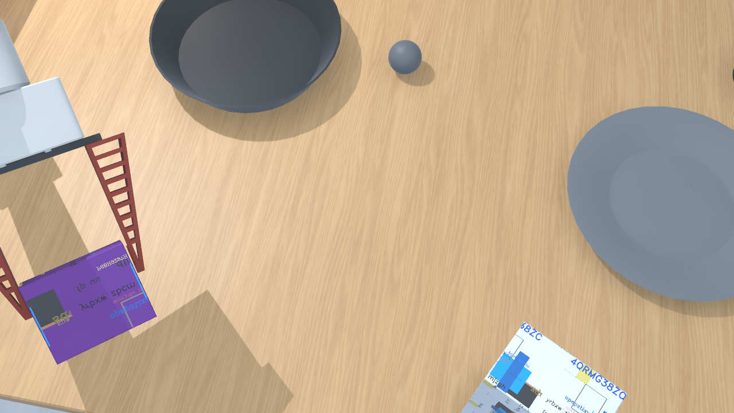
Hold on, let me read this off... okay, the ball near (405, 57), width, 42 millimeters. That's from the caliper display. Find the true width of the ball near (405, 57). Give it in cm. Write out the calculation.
Physical size = 4.2 cm (as stated)
Answer: 4.2 cm
